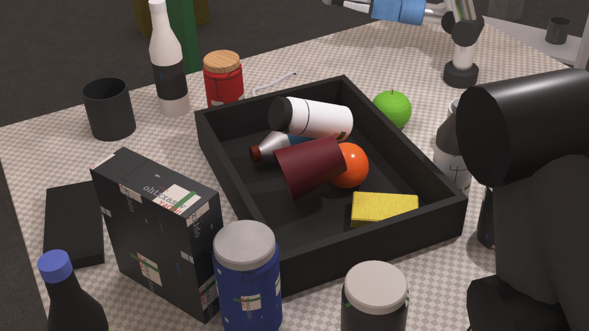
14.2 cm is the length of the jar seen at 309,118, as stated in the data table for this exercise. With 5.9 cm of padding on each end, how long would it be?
26 cm
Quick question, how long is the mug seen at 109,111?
12.5 cm
